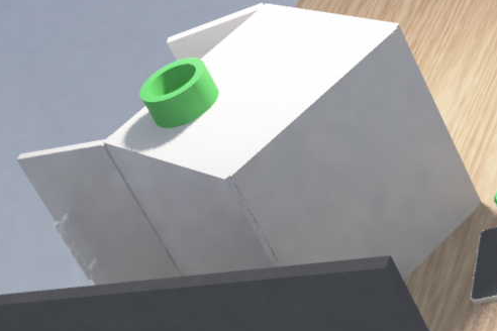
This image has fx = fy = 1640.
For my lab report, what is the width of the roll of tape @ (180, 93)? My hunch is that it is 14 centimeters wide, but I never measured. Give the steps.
Distance ~ 234.9 cm
Endpoints: (148, 109), (210, 76)
Apparent size = sqrt((210 - 148)**2 + (109 - 76)**2) = 70 px
Physical size = distance * apparent size / focal length = 234.9 * 70 / 1640 = 10.0 cm
